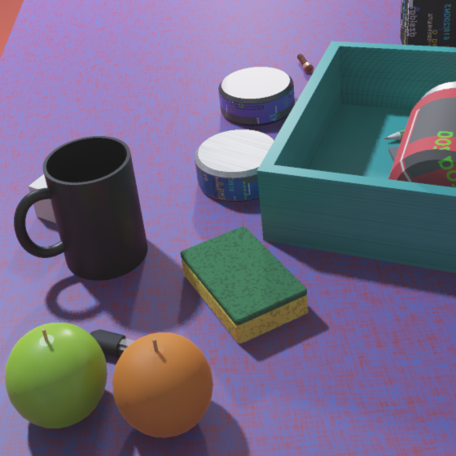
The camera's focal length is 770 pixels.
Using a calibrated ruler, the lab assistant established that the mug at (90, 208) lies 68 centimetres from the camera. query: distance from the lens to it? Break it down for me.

Depth ≈ 68.0 cm (given)
Answer: 68.0 cm
